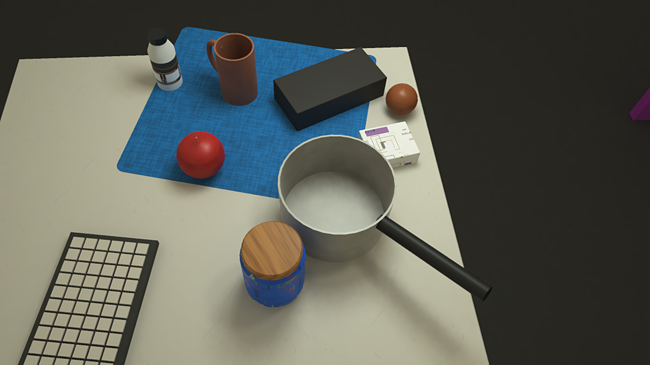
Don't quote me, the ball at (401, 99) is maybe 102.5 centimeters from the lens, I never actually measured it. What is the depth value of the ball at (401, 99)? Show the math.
Actual size ≈ 5.5 cm
Edge pixels: (390, 110), (413, 87)
Size in pixels = √((413 - 390)² + (110 - 87)²) = 33 px
Focal length ≈ 520 px
Depth = focal length · actual size / size in pixels = 520 · 5.5 / 33 = 86.7 cm
